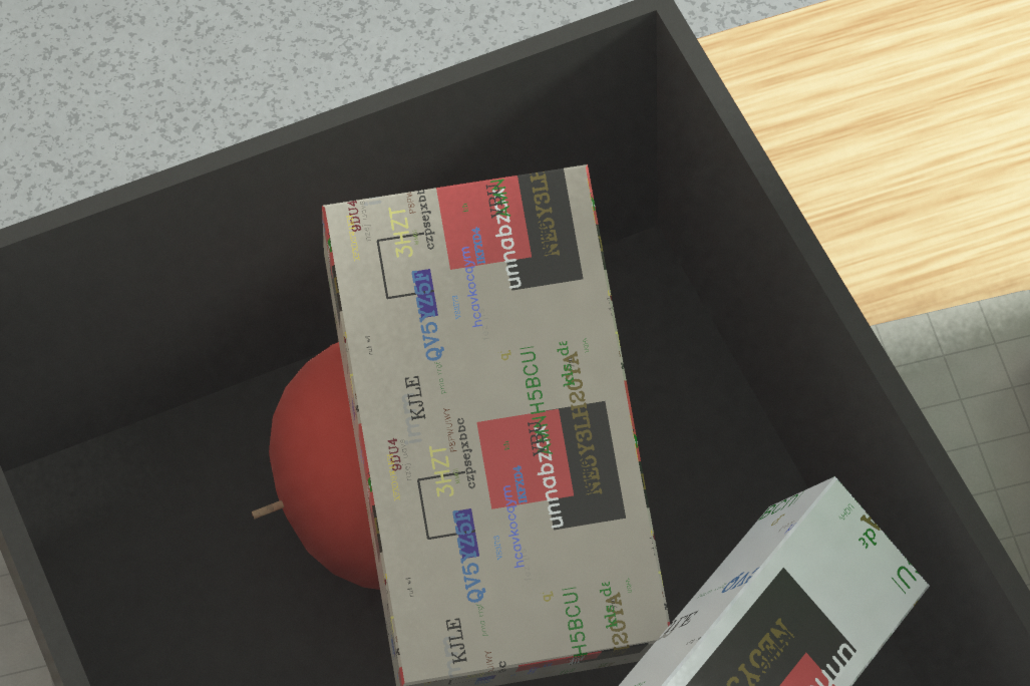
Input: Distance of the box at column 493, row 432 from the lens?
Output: 90.7 cm
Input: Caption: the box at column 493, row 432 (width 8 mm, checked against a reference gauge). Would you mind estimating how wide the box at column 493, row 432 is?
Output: 8 mm can't be right. It looks like about 8 cm.
